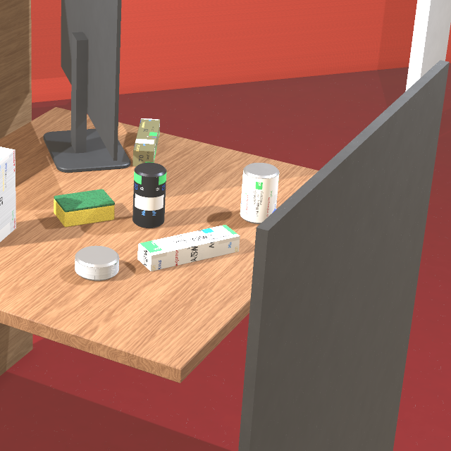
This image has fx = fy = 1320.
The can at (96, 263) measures 0.08 m across.
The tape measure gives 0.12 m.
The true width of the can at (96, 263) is 0.12 m.
